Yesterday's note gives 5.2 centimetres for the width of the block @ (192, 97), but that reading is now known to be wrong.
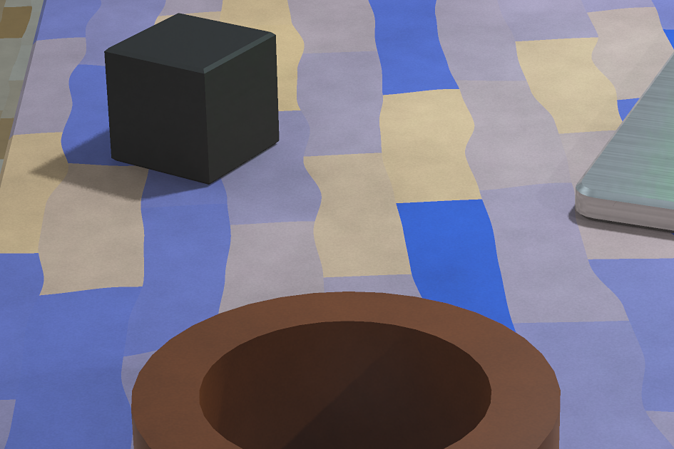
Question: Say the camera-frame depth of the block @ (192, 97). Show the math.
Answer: Real span ≈ 6.5 cm
Opposite edges: (108, 101), (277, 95)
Apparent span = sqrt((277 - 108)^2 + (101 - 95)^2) = 169 px
Focal length ≈ 2100 px
Depth = focal length * real span / apparent span = 2100 * 6.5 / 169 = 80.8 cm
